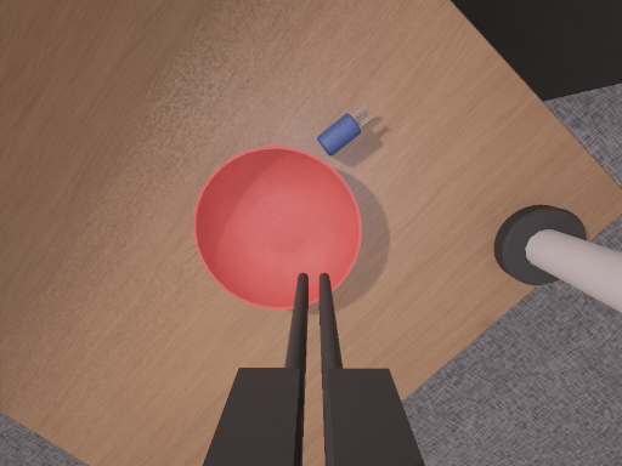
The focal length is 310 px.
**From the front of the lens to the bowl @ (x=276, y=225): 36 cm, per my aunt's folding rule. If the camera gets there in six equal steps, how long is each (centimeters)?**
6 cm

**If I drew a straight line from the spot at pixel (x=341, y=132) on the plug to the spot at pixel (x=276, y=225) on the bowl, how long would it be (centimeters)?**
Approx. 12.9 cm

